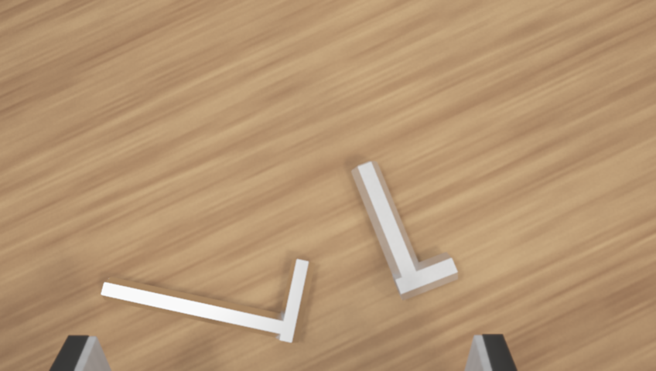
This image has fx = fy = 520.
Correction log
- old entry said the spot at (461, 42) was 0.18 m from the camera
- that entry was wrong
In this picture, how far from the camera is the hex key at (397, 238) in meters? 0.161
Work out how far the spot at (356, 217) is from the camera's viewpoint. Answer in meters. 0.17
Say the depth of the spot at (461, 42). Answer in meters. 0.179
